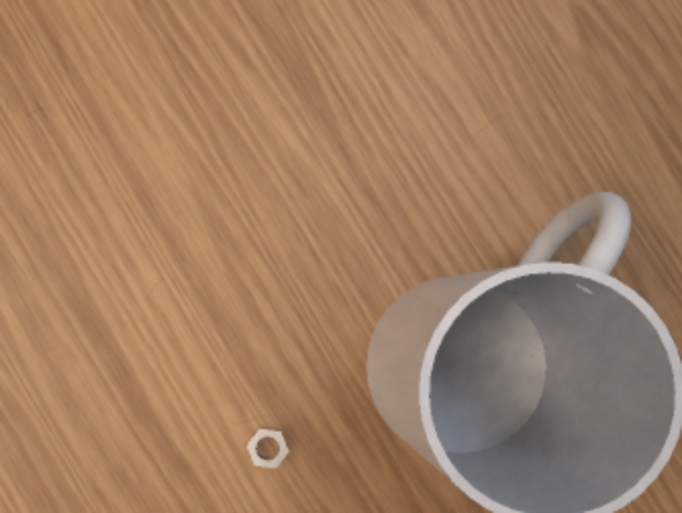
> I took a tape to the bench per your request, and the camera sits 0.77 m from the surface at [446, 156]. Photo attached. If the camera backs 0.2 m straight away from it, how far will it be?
0.97 m
